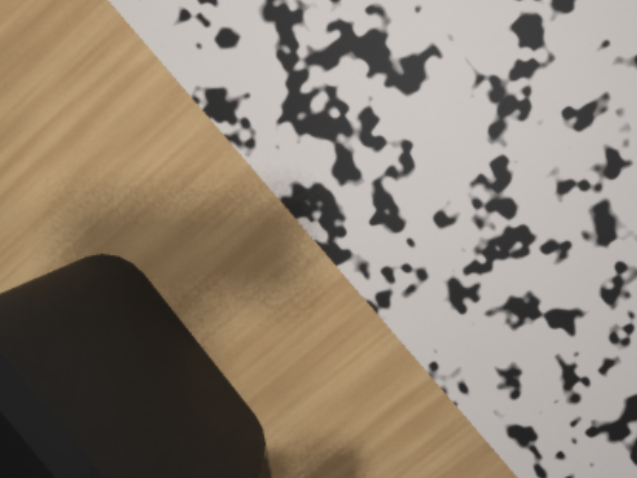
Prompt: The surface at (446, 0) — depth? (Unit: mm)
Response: 185 mm.

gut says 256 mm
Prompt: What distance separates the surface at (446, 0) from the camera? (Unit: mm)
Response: 185 mm.

